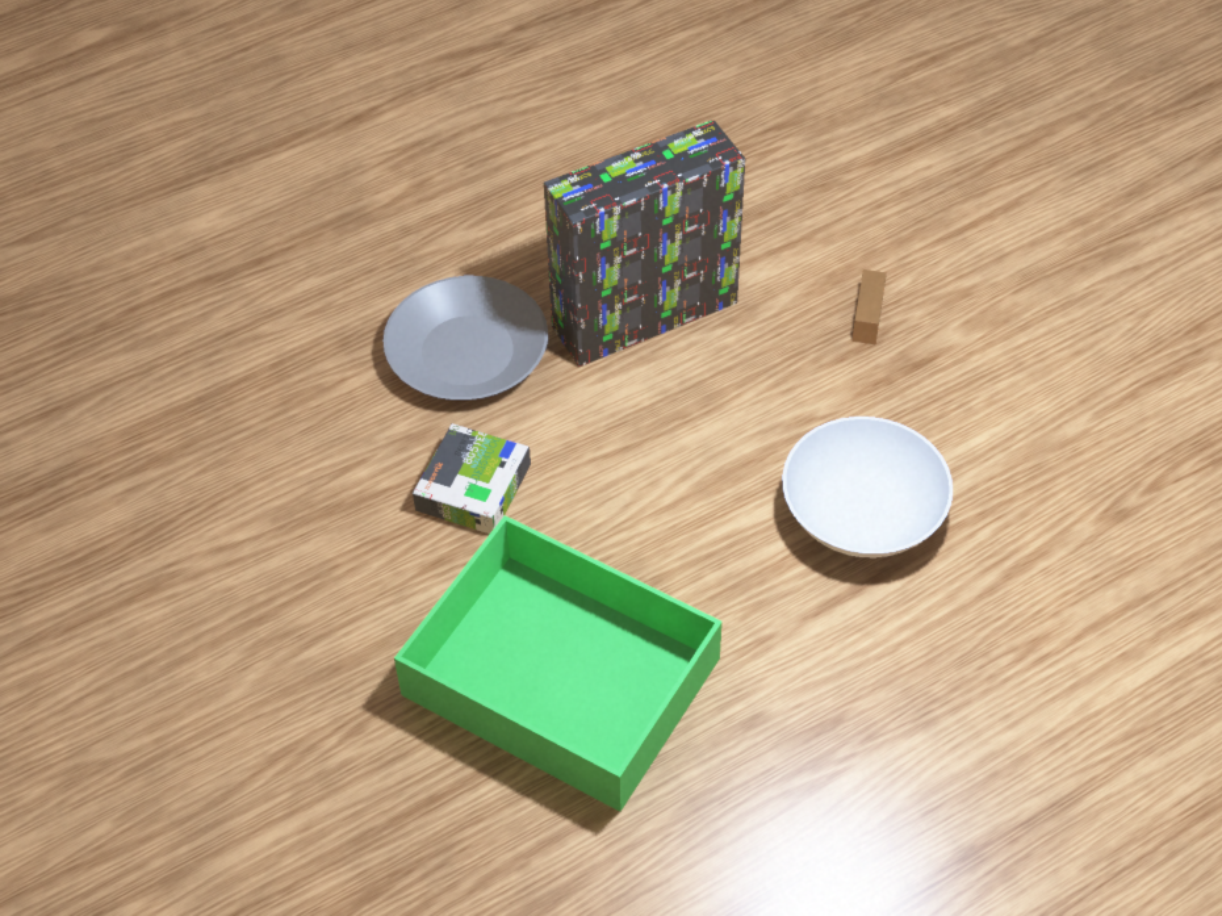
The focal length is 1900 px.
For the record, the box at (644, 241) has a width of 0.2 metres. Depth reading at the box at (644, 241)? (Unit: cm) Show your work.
Physical size = 20.0 cm (given)
Edge pixels: (549, 278), (742, 207)
Apparent size = √((742 − 549)² + (278 − 207)²) = 206 px
Depth = focal length × physical size ÷ apparent size = 1900 × 20.0 ÷ 206 = 184.5 cm
